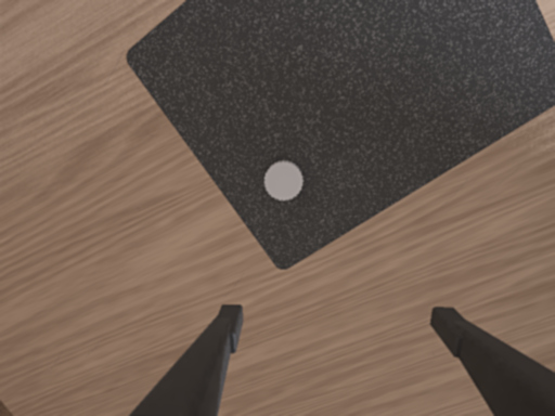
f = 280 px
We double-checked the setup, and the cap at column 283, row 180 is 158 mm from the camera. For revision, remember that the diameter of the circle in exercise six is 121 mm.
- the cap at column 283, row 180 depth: 158 mm
